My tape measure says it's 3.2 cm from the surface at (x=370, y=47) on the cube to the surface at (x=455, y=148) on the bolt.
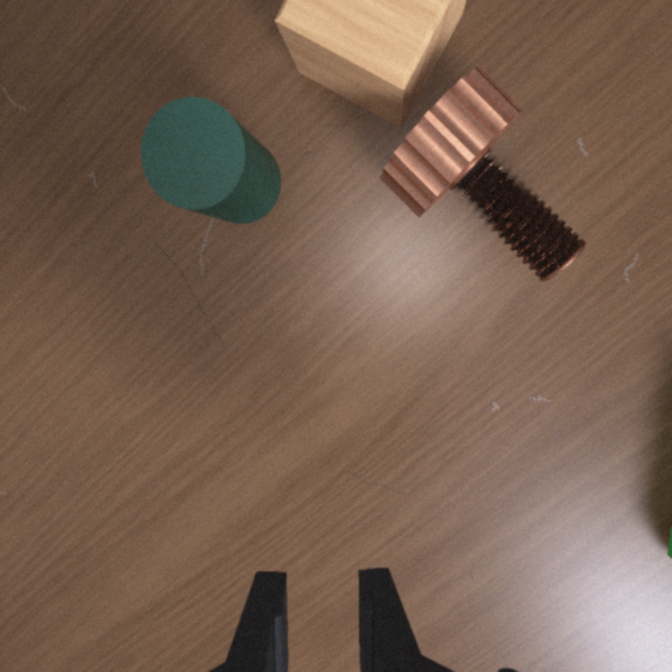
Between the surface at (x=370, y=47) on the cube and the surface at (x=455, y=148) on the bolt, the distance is 3.2 cm.
